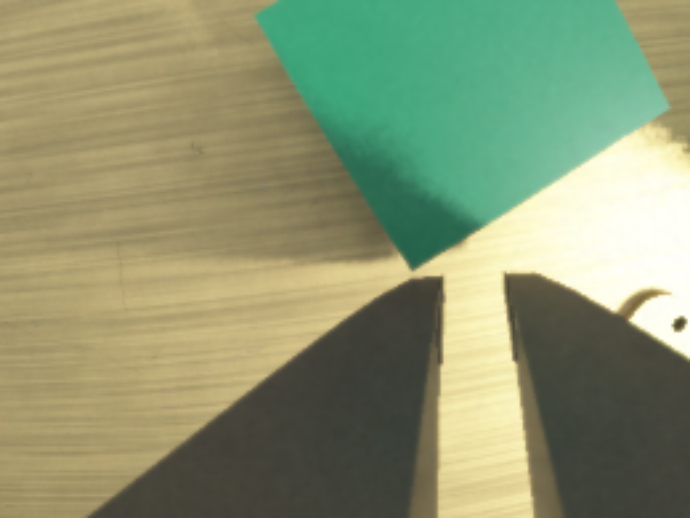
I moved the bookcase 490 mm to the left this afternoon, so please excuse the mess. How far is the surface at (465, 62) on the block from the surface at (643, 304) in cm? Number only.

7.3

